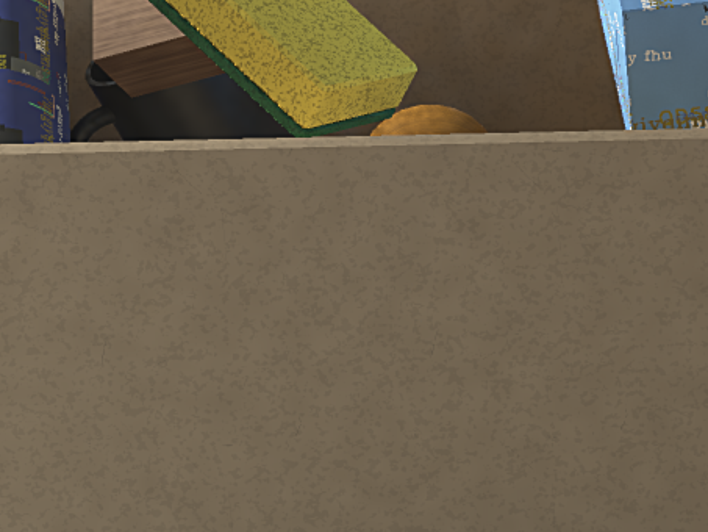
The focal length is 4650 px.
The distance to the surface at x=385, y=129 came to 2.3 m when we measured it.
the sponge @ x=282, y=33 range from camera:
2.1 m
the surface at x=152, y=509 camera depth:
2.1 m
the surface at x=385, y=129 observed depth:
2.3 m
